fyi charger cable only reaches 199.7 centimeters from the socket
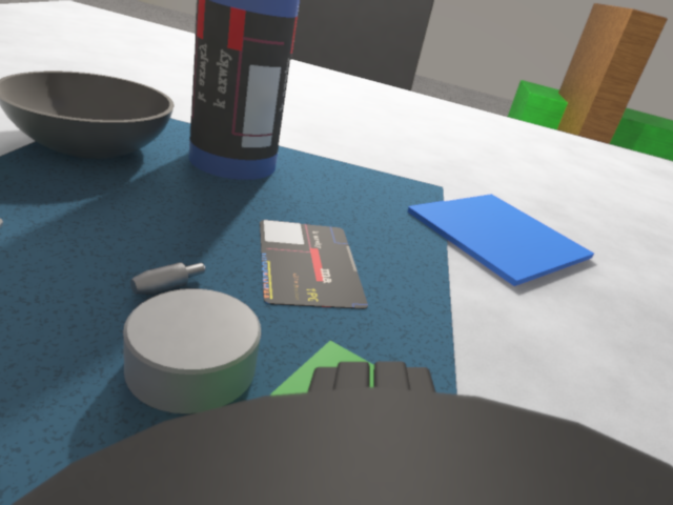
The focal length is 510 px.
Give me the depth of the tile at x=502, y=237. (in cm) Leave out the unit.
36.6

